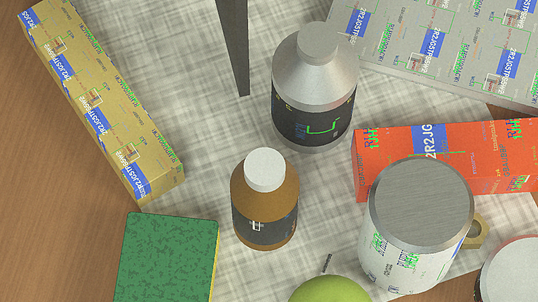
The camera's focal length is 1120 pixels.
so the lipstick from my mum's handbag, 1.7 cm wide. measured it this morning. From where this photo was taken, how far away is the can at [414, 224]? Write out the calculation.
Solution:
Physical span: about 7.2 cm
Edges: (367, 202), (459, 248)
Span in pixels = sqrt((459 - 367)^2 + (248 - 202)^2) = 103 px
Depth = focal length * physical span / span in pixels = 1120 * 7.2 / 103 = 78.3 cm
